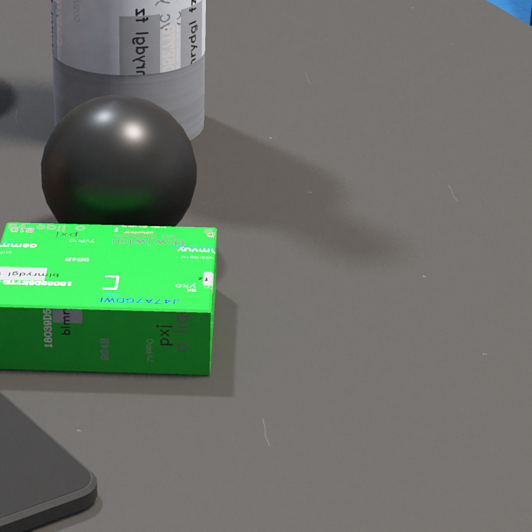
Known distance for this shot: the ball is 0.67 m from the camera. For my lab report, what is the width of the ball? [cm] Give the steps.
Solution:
Distance ≈ 67.0 cm (from the question)
Opposite edges: (42, 158), (196, 162)
Apparent size = √((196 - 42)² + (162 - 158)²) = 154 px
Focal length ≈ 1740 px
Real size = distance × apparent size / focal length = 67.0 × 154 / 1740 = 5.9 cm
